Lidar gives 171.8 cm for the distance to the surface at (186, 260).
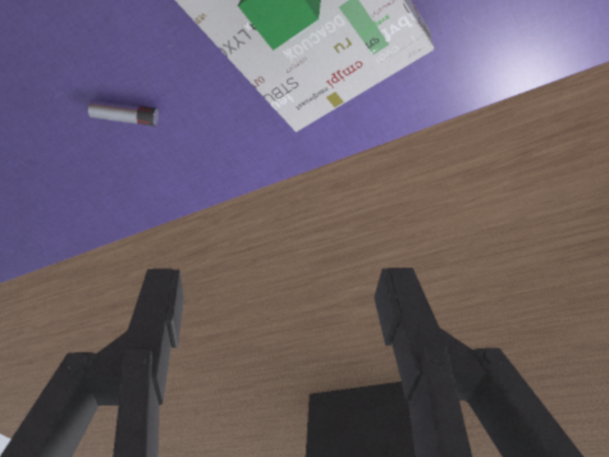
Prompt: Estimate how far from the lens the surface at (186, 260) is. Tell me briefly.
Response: The camera depth at the surface at (186, 260) is 171.8 cm.

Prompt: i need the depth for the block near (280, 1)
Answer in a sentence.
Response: The block near (280, 1) has a depth from the camera of 24 cm.

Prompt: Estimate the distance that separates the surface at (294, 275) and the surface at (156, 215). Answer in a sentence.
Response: The Euclidean distance from the surface at (294, 275) to the surface at (156, 215) measures 130.1 cm.

